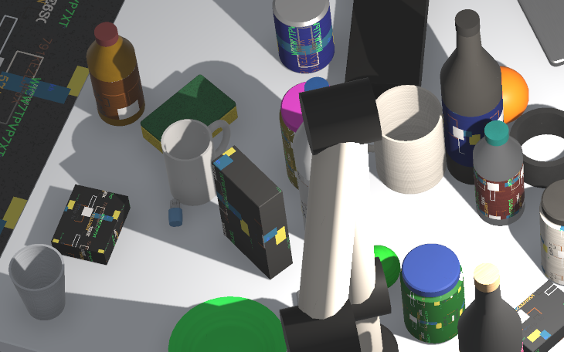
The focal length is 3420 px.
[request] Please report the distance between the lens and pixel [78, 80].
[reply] About 18 feet
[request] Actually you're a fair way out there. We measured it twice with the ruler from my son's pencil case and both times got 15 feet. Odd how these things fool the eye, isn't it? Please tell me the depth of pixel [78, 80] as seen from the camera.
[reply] 15 feet
